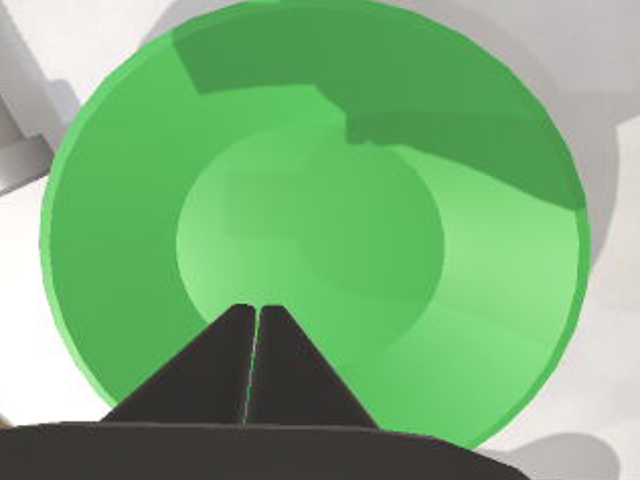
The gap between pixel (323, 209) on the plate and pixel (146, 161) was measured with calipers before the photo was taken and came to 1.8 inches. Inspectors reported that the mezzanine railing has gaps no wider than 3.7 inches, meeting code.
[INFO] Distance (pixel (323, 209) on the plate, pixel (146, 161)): 1.8 inches
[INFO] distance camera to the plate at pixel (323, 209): 5 inches
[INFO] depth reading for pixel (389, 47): 3.8 inches
